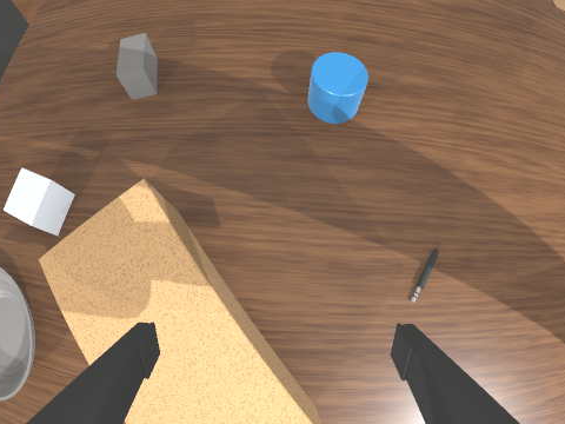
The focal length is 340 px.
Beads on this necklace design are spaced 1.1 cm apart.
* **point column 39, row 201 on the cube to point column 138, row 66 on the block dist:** 15 cm
